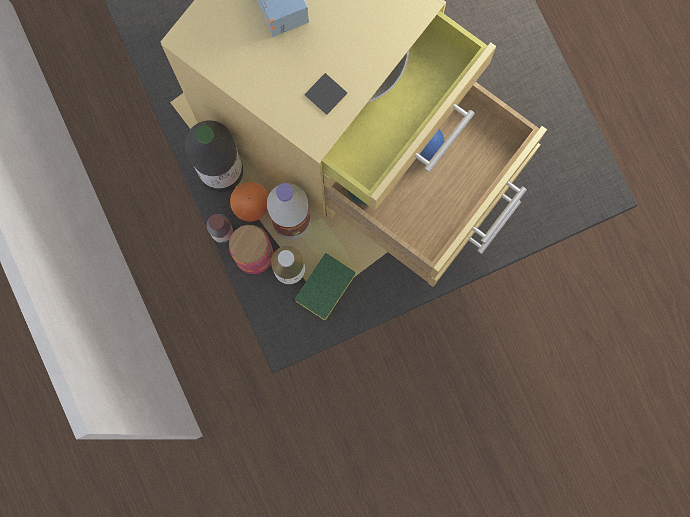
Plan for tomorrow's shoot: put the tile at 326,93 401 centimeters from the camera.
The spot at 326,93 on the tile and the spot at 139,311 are 137 centimeters apart.
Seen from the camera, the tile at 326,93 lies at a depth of 202 centimeters.
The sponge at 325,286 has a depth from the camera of 248 centimeters.
